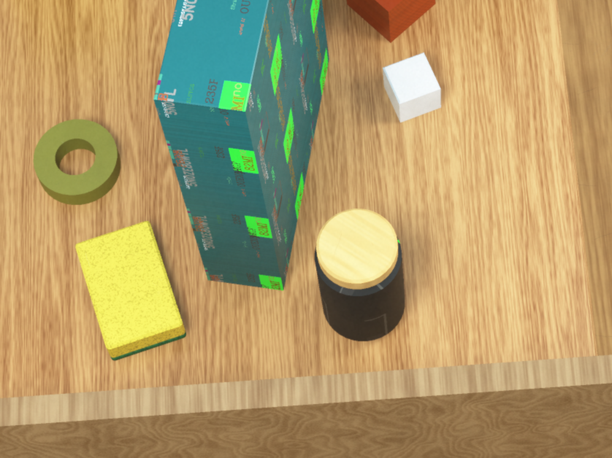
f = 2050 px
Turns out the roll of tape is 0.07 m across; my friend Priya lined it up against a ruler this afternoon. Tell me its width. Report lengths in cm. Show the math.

Real span = 7.0 cm, as given
No estimate is needed, so the answer is 7.0 cm.
